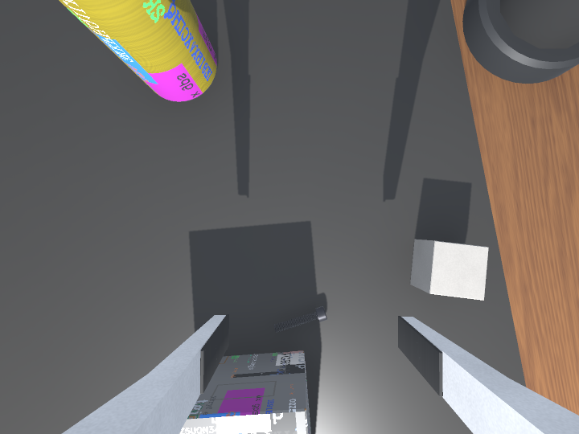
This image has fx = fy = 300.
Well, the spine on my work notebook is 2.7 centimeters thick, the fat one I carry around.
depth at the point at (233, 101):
22 centimeters.
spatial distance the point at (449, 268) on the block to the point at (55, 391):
28 centimeters.
